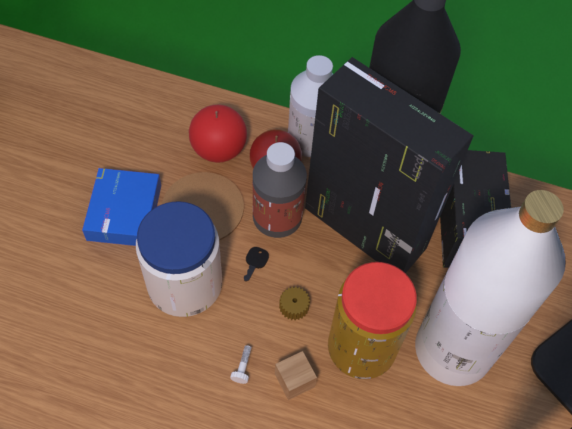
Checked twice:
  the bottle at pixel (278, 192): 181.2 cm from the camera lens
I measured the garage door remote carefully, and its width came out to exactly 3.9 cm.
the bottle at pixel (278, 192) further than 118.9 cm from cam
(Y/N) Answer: Y.
